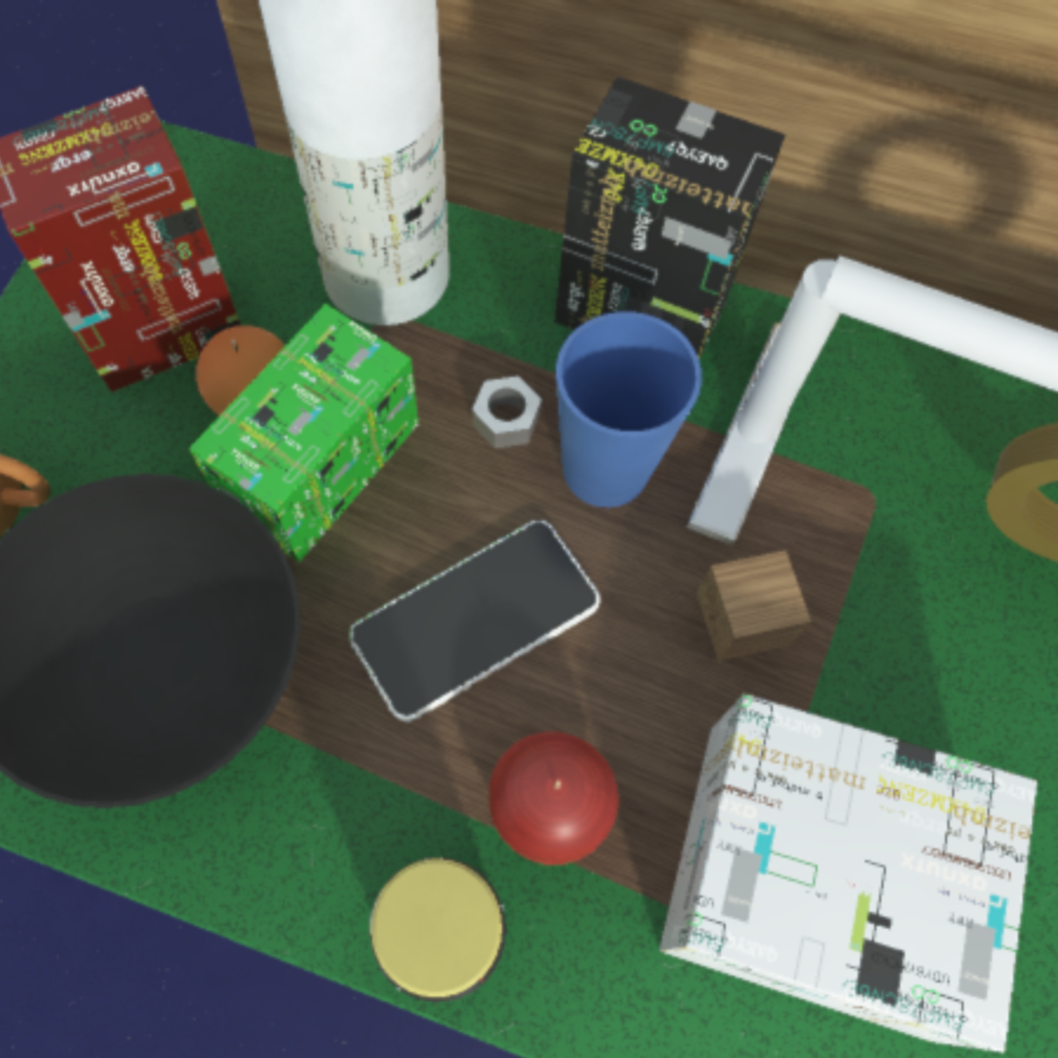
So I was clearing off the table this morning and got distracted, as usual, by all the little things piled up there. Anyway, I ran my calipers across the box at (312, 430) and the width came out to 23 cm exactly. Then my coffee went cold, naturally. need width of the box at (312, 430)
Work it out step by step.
Real span = 23.0 cm (from the question)
So the width is 23.0 cm.
